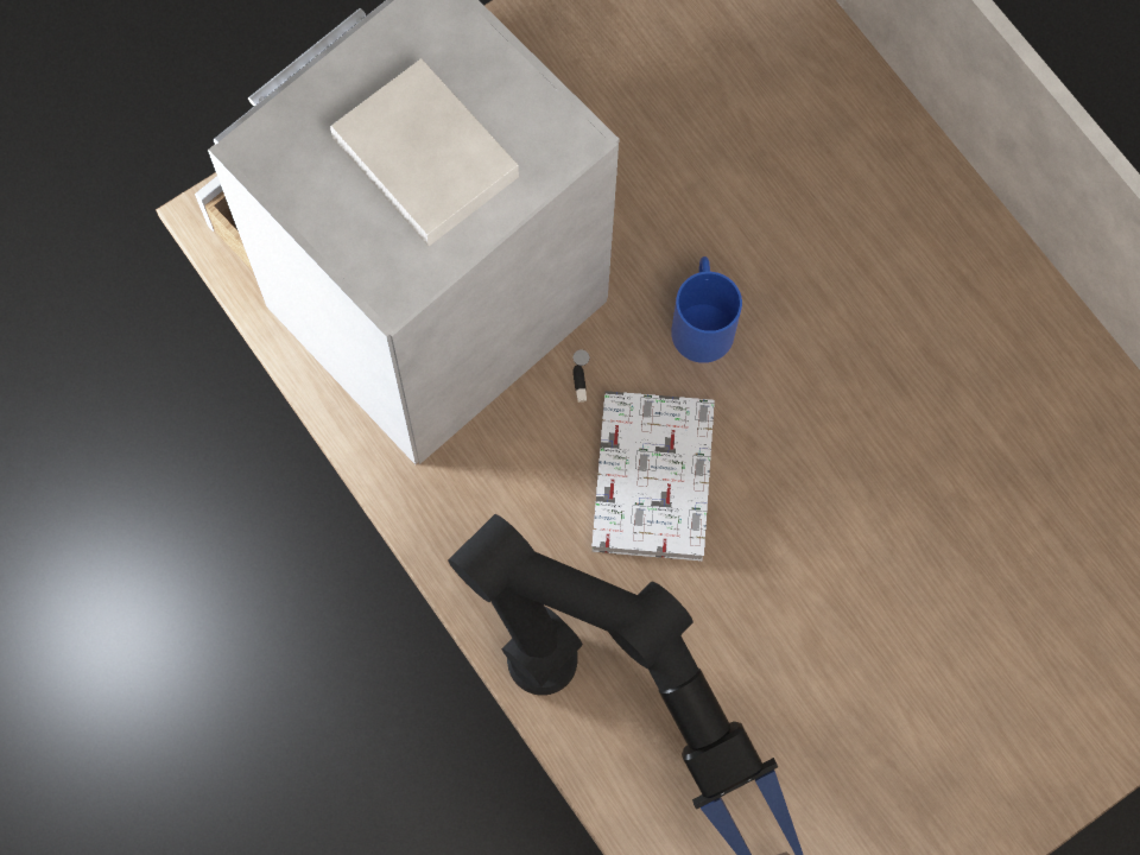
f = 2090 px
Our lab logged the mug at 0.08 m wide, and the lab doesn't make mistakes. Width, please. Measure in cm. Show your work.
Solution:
True span ≈ 8.0 cm (given)
So the width is 8.0 cm.
